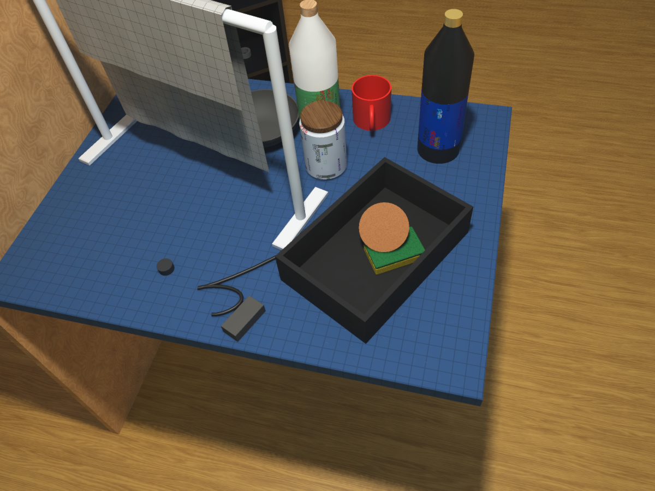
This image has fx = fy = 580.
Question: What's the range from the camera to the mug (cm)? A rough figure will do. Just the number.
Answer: 122

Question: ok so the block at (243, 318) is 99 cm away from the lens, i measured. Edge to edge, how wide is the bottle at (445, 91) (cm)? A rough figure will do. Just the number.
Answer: 9

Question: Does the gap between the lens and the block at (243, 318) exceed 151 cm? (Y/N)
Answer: N

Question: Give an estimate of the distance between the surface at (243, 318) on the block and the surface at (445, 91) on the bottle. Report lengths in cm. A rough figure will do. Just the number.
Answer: 54

